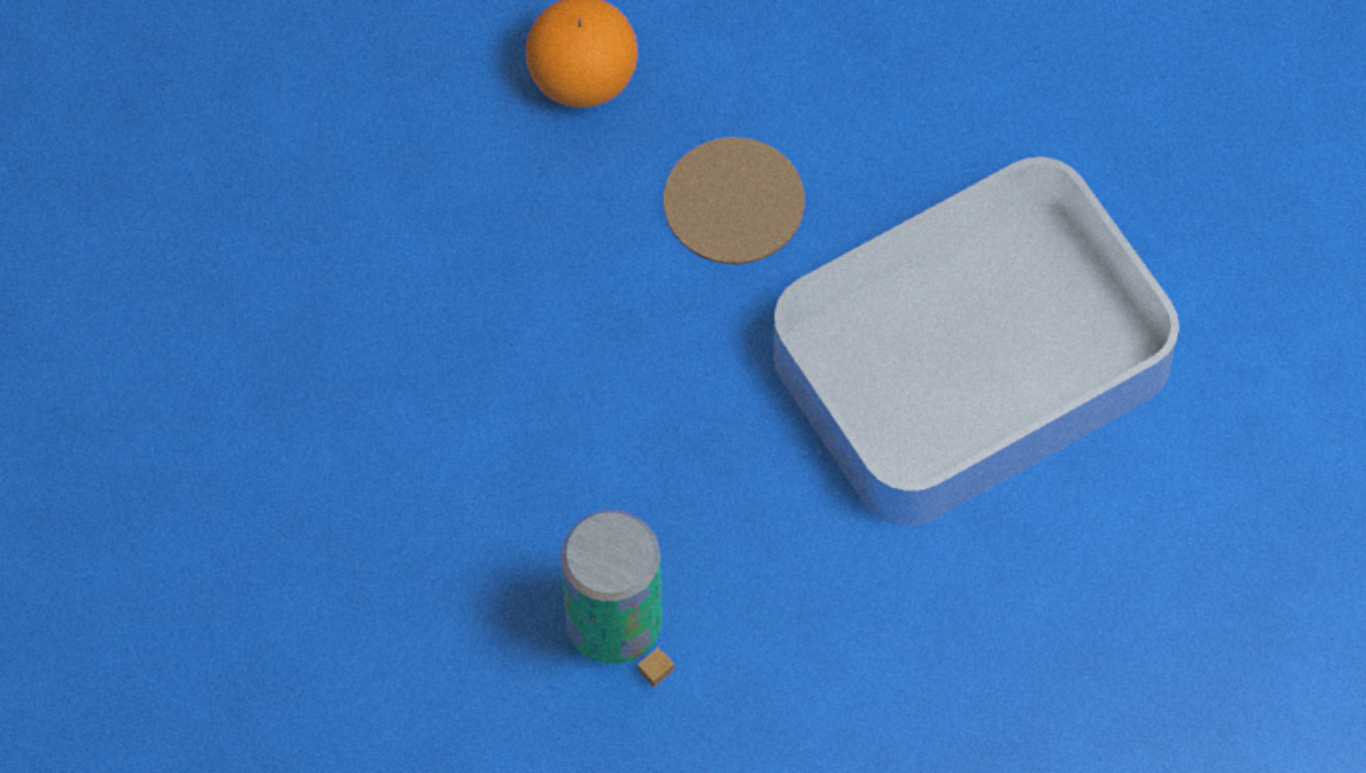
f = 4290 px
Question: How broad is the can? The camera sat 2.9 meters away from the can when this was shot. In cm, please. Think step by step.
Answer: Depth = 290.0 cm (from the question)
Edge pixels: (563, 588), (658, 584)
Size in pixels = sqrt((658 - 563)**2 + (588 - 584)**2) = 95 px
True size = depth * size in pixels / focal length = 290.0 * 95 / 4290 = 6.4 cm
